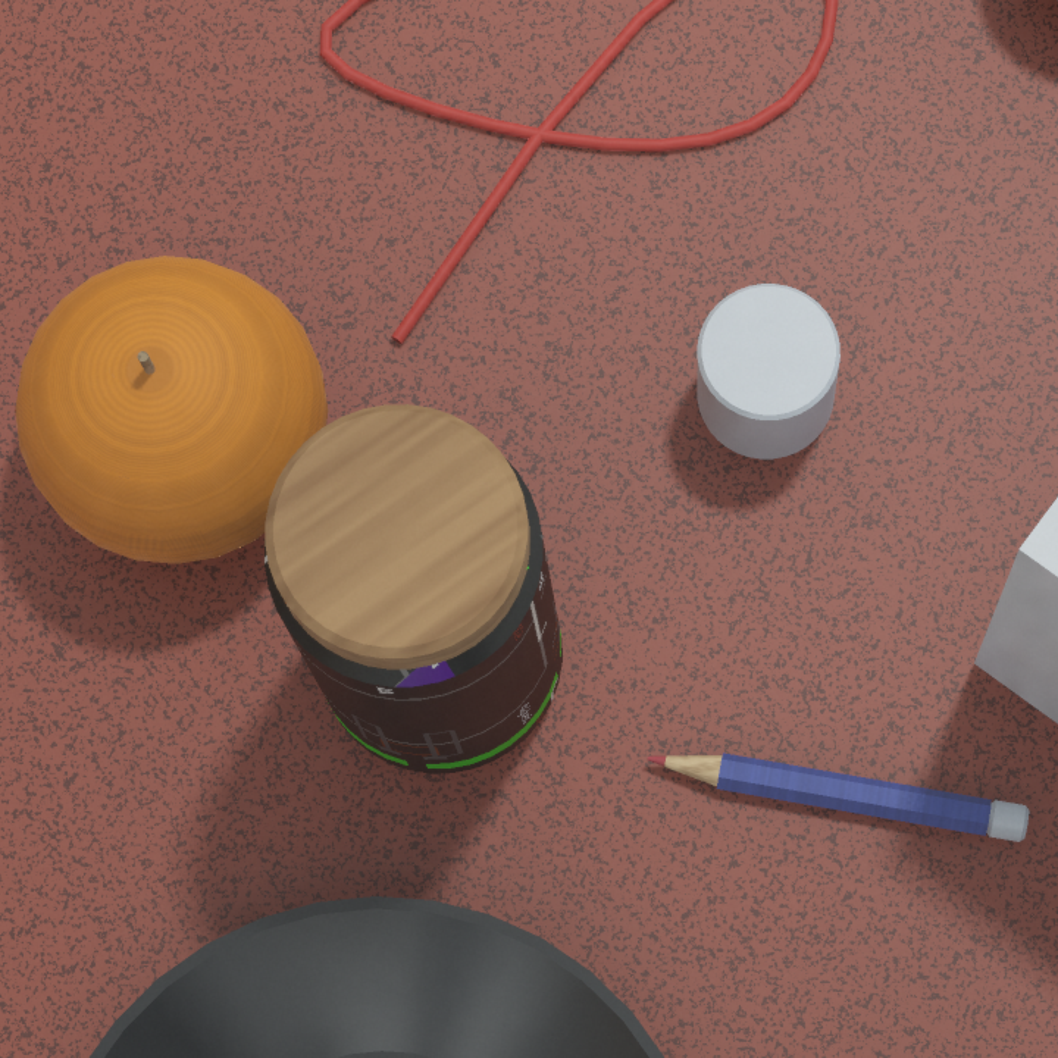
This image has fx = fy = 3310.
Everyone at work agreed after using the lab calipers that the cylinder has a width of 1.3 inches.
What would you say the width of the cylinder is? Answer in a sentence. The stated value is 1.3 inches.
